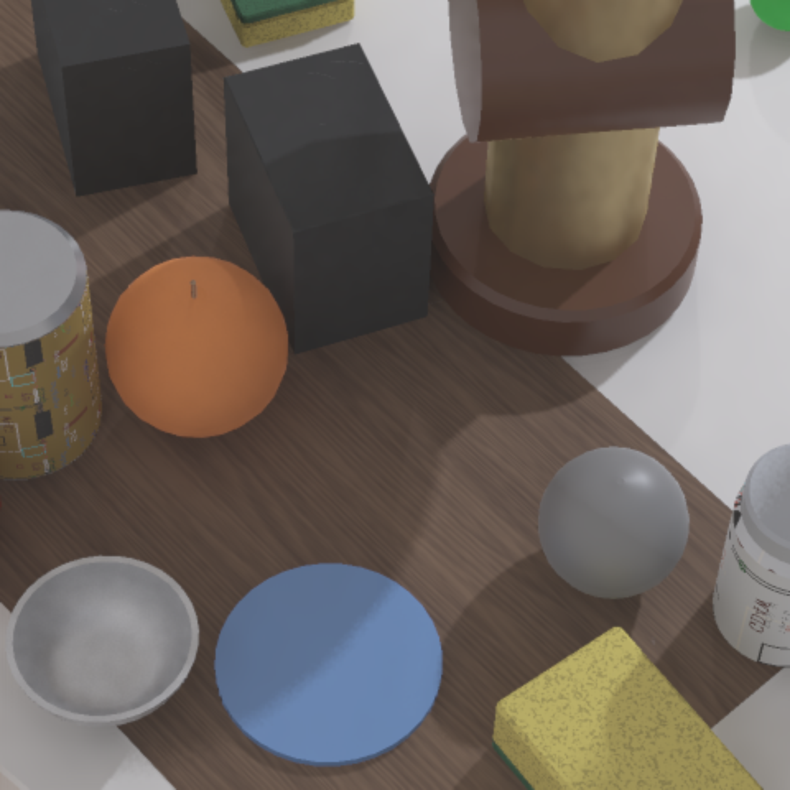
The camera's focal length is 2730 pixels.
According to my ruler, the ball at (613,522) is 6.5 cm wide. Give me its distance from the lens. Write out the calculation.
Real size ≈ 6.5 cm (given)
Edge pixels: (560, 469), (666, 575)
Size in pixels = √((666 − 560)² + (575 − 469)²) = 150 px
Distance = focal length × real size / size in pixels = 2730 × 6.5 / 150 = 118.3 cm
